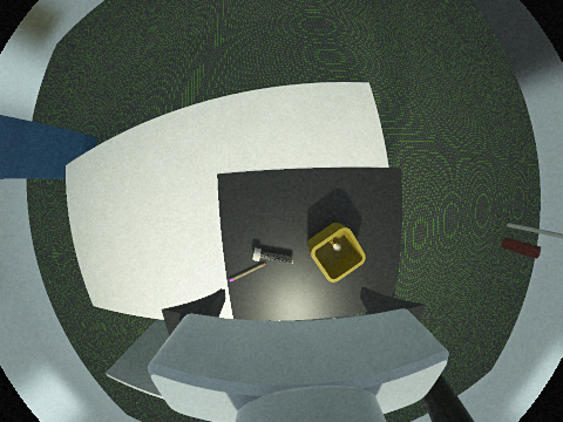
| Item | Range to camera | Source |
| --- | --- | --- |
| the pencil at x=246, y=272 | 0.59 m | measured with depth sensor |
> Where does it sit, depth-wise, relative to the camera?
0.59 m
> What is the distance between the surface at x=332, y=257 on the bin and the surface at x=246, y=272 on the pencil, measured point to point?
0.268 m
